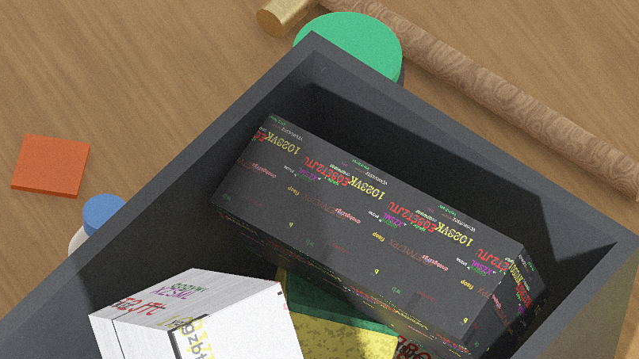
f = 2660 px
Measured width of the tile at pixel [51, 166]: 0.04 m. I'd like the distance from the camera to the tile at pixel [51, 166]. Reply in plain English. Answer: The range from the camera to the tile at pixel [51, 166] is 1.59 m.
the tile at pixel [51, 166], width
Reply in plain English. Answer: The true width of the tile at pixel [51, 166] is 0.04 m.
